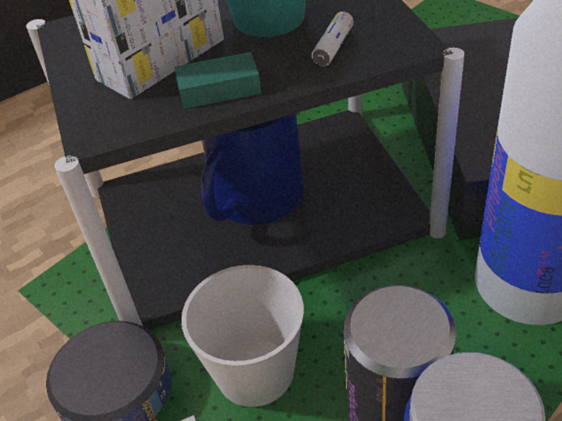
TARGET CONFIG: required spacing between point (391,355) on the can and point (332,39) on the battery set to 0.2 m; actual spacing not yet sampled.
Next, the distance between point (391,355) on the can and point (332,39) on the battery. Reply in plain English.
About 0.223 m, straight-line.

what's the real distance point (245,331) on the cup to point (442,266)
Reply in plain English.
Around 0.175 m, point to point.

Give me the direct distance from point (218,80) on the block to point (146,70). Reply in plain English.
roughly 0.054 m

